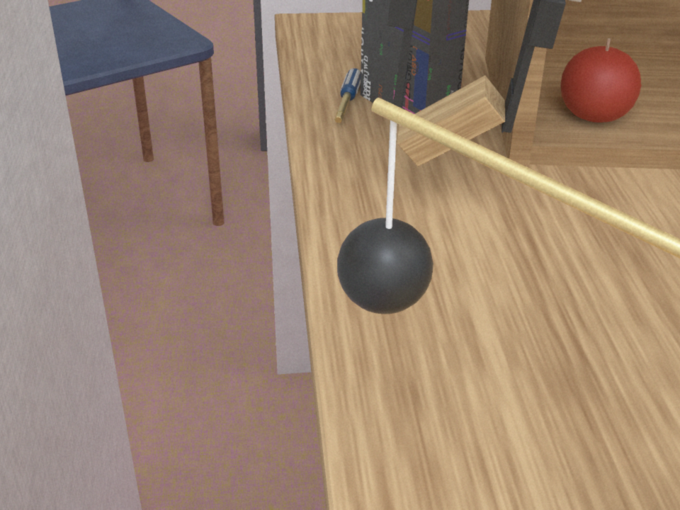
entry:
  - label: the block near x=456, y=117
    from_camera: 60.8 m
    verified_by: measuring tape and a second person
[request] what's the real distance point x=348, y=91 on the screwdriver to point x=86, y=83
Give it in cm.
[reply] 114.1 cm
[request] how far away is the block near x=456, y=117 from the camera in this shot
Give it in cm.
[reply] 60.8 m can't be right. It looks like about 60.8 cm.
